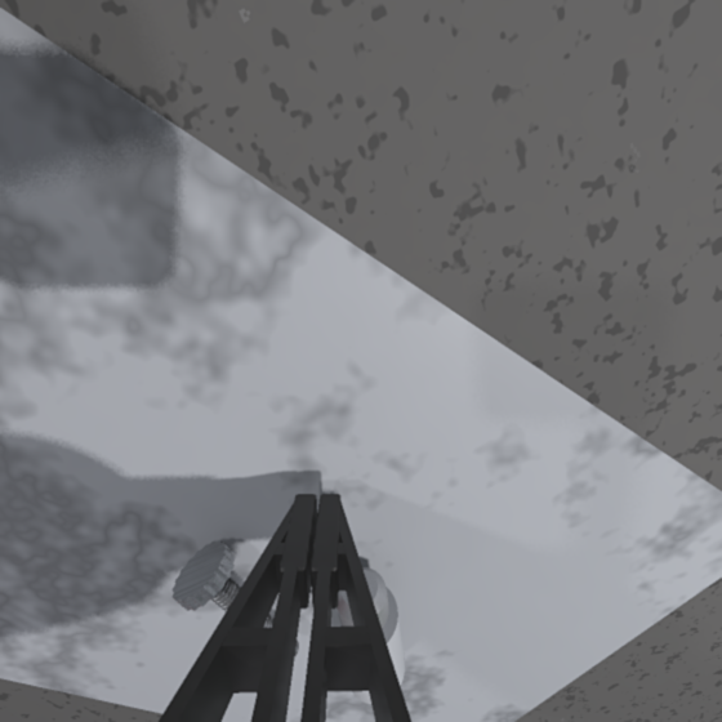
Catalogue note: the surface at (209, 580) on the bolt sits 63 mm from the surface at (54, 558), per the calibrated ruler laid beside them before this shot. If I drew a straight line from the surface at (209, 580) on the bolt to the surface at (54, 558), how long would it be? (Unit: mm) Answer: 63
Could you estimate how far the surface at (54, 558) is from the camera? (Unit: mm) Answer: 111
